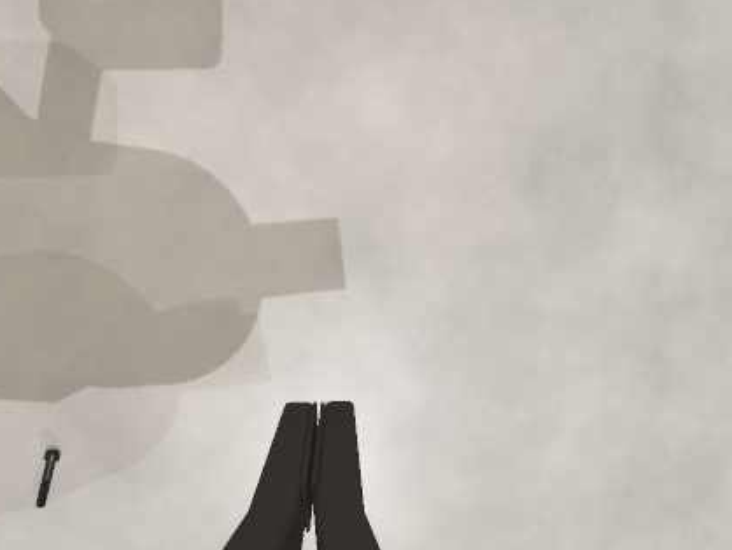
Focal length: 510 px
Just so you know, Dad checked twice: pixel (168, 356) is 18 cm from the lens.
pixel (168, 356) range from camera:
18 cm
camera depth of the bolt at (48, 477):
17 cm
